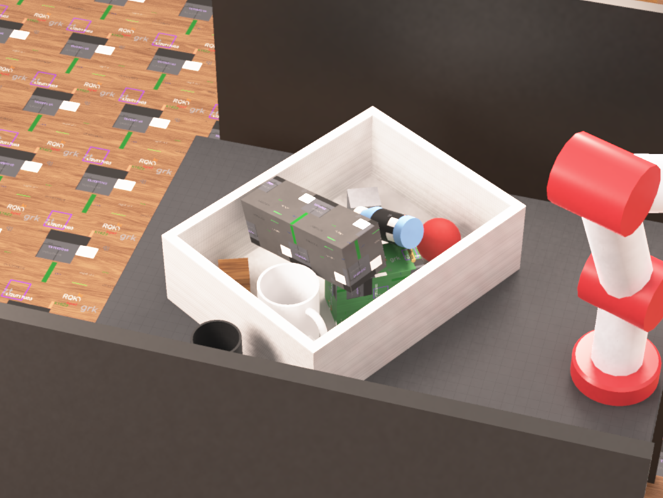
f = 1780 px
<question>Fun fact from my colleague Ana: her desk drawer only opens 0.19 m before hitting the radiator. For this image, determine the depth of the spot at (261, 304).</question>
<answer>2.3 m</answer>
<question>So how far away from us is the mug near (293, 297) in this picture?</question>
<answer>2.43 m</answer>
